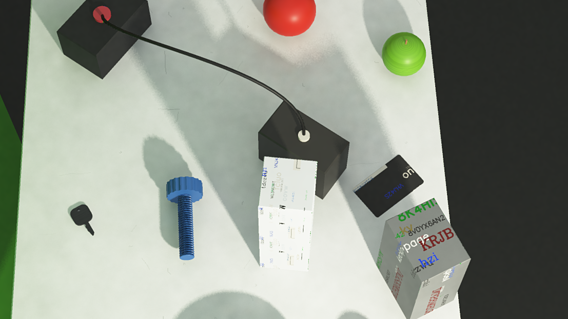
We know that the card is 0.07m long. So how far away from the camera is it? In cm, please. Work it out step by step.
True size = 7.0 cm (given)
Endpoints: (364, 203), (411, 167)
Size in the image = √((411 - 364)² + (203 - 167)²) = 59 px
Focal length ≈ 1210 px
Depth = focal length · true size / size in the image = 1210 · 7.0 / 59 = 143.6 cm
